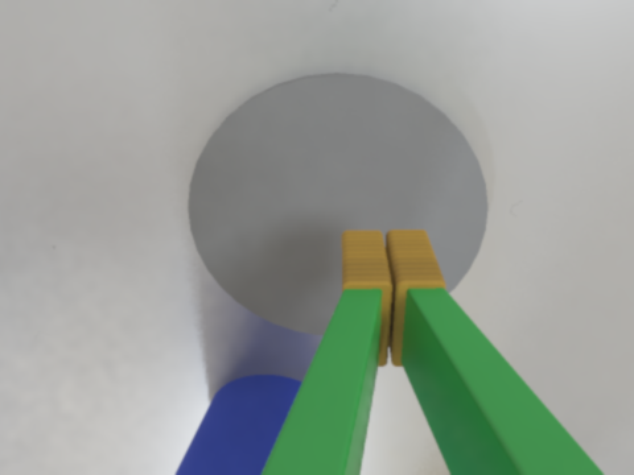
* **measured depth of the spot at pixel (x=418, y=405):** 19.2 cm
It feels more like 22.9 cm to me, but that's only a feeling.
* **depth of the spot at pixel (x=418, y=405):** 19.2 cm
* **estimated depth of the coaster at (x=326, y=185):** 13.2 cm
